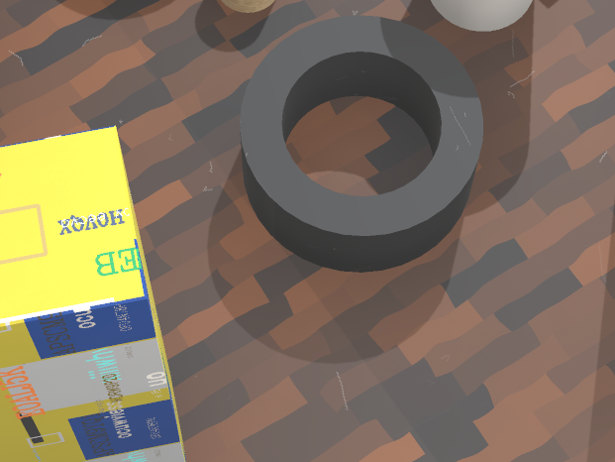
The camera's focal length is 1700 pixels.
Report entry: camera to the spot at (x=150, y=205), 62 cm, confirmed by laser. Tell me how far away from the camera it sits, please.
62 cm.
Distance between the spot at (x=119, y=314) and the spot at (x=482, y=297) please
23.8 cm.
